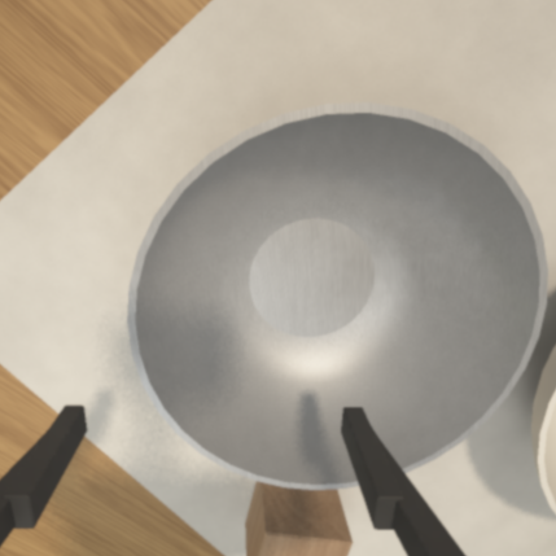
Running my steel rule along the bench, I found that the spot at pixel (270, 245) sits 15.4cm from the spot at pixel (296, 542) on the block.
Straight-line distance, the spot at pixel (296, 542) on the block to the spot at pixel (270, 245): 15.4cm.
